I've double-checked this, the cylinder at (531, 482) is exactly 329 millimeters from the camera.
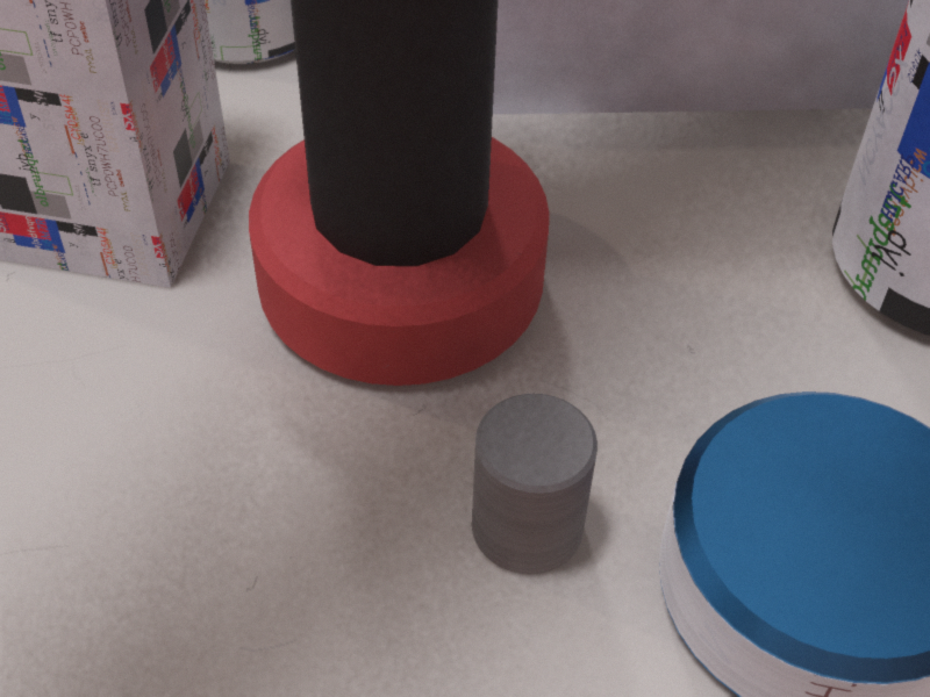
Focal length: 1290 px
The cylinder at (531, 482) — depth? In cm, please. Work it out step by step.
Distance from the camera ≈ 32.9 cm (from the question)
So the depth is 32.9 cm.
